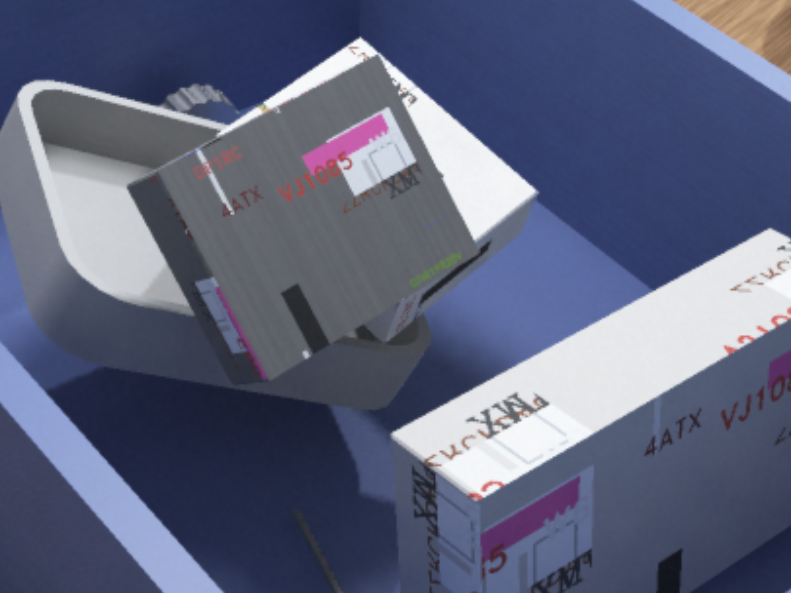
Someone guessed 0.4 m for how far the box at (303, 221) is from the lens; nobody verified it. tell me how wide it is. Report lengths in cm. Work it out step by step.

Distance ≈ 55.5 cm
Endpoints: (183, 290), (433, 158)
Size in pixels = √((433 − 183)² + (290 − 158)²) = 283 px
Focal length ≈ 1800 px
Physical size = distance × size in pixels / focal length = 55.5 × 283 / 1800 = 8.7 cm
